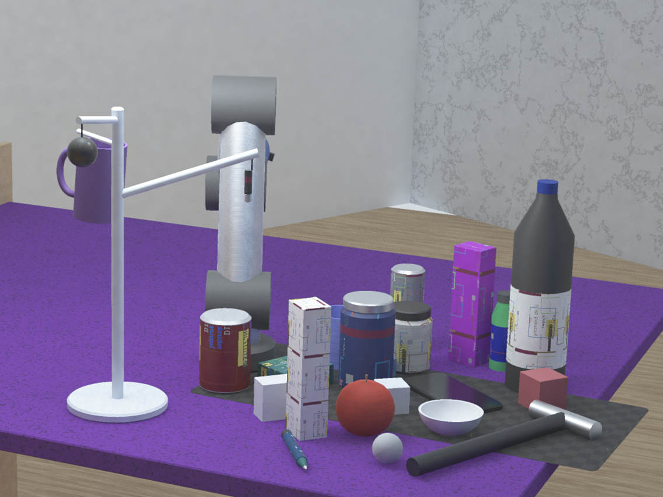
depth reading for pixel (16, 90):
19.1 ft.
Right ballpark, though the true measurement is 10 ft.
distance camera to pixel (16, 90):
10 ft.
